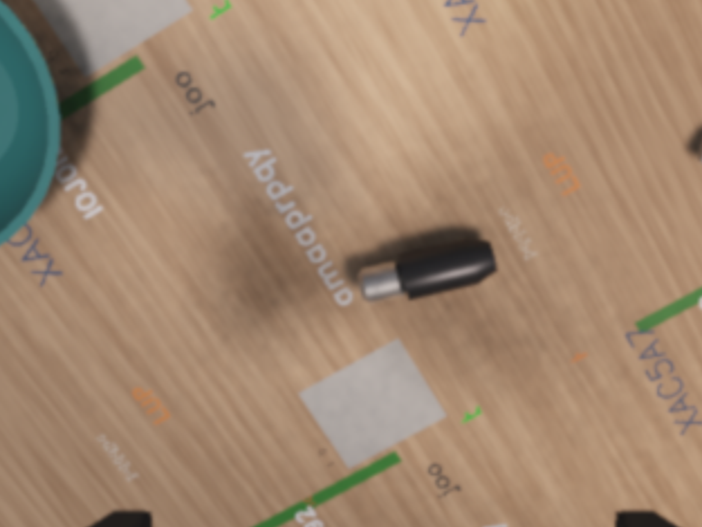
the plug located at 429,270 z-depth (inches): 9.9
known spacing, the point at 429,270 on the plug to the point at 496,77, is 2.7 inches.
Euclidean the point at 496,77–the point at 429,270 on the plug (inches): 2.7
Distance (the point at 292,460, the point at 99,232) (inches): 4.4
